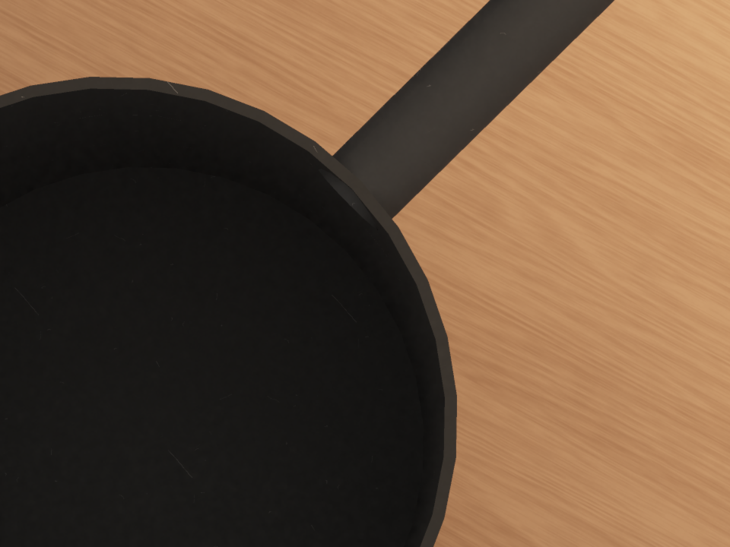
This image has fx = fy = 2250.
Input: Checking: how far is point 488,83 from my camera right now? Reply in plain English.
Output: Point 488,83 is at a depth of 0.551 m.
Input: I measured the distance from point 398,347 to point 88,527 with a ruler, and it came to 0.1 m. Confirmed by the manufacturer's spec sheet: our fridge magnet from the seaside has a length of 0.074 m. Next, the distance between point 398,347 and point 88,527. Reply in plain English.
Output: The Euclidean distance from point 398,347 to point 88,527 measures 0.1 m.
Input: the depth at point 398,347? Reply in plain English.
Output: Measured from the camera, point 398,347 is 0.634 m away.
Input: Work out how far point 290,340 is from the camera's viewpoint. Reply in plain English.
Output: The distance from the camera to point 290,340 is 0.634 m.
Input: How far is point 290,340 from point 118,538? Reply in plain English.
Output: In the real scene, point 290,340 and point 118,538 are separated by 0.073 m, point to point.
